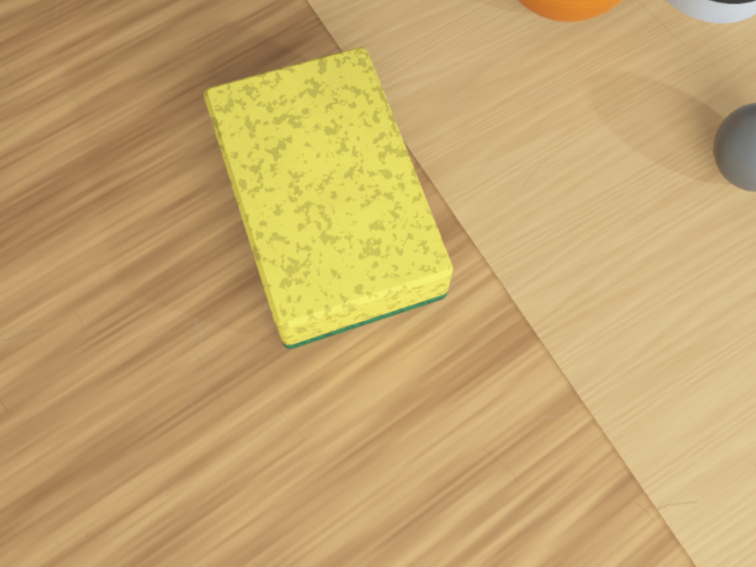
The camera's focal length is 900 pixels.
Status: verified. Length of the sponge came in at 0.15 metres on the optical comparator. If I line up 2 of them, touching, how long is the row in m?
0.3 metres
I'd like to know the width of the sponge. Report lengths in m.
0.09 metres
